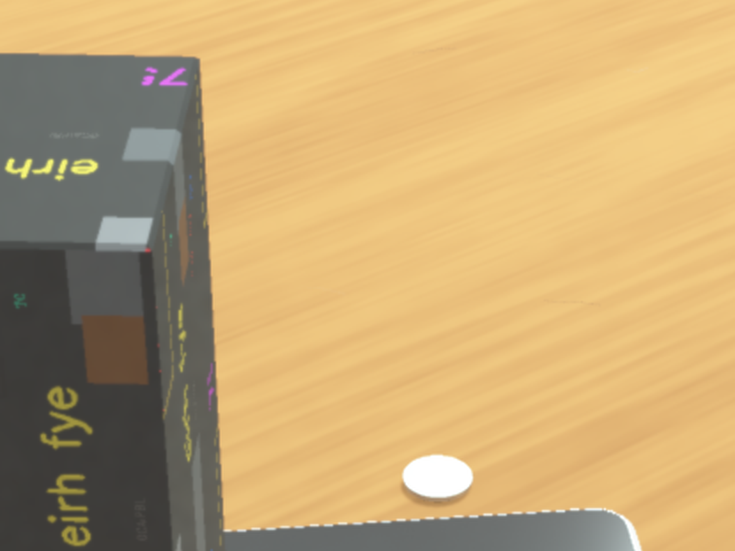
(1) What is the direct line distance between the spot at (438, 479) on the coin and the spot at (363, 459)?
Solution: 2.5 cm
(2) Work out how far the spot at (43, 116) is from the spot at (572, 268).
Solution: 39.2 cm
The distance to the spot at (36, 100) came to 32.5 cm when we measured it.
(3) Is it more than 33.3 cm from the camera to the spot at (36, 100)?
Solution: no
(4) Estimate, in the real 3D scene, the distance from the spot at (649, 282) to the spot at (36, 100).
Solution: 36.4 cm
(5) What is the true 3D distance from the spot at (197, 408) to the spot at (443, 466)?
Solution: 24.1 cm
